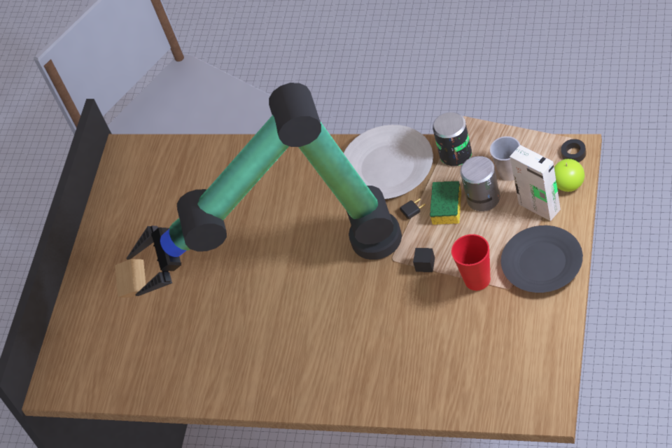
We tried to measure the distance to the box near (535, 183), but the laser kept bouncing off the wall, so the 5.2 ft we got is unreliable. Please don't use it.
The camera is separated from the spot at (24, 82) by 17.4 ft.
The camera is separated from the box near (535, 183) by 10.9 ft.
